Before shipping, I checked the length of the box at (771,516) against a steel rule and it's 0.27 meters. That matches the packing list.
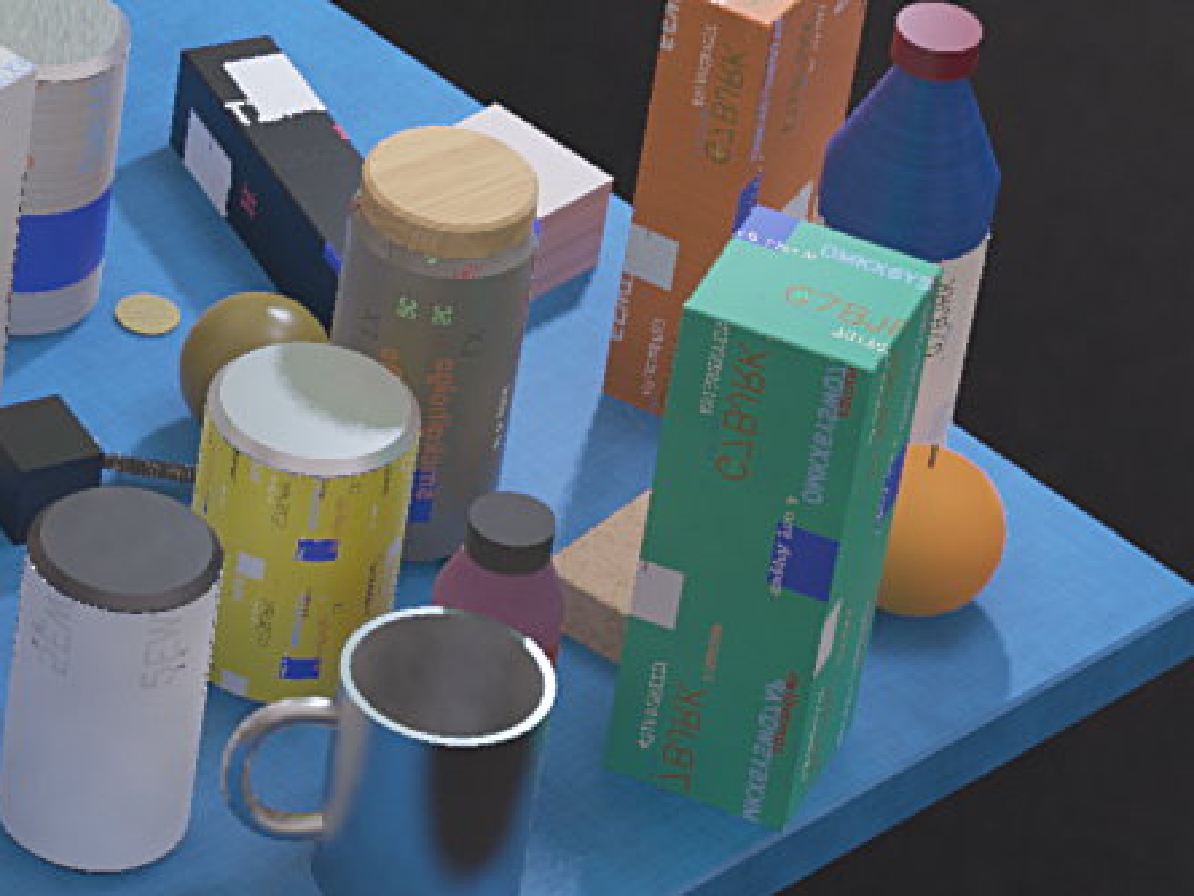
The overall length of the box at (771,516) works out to 0.27 meters.
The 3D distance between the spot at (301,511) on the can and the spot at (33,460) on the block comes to 0.18 meters.
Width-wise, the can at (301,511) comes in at 0.09 meters.
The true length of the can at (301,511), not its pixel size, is 0.16 meters.
